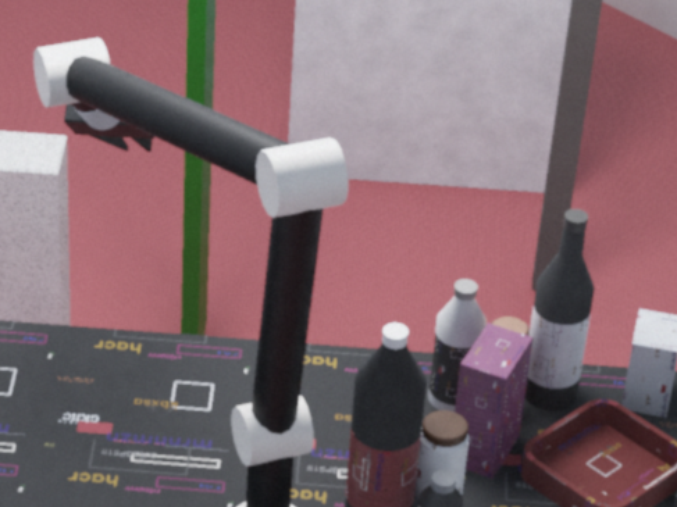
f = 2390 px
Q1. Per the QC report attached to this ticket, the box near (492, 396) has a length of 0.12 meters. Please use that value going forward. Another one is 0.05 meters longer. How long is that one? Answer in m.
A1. 0.17

